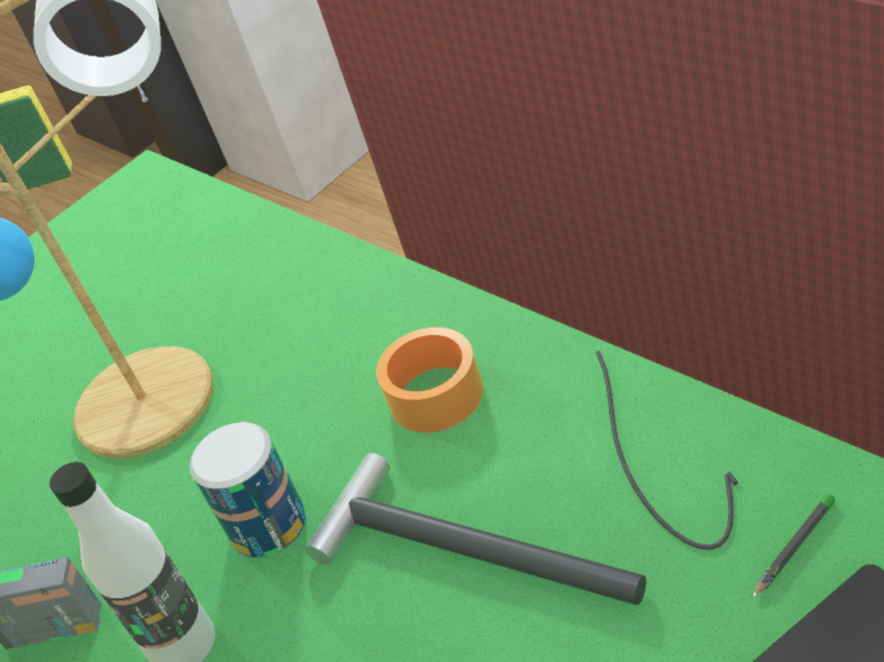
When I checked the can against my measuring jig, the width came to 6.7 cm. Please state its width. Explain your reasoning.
Real size = 6.7 cm, as given
There's nothing to calculate: the width is 6.7 cm.
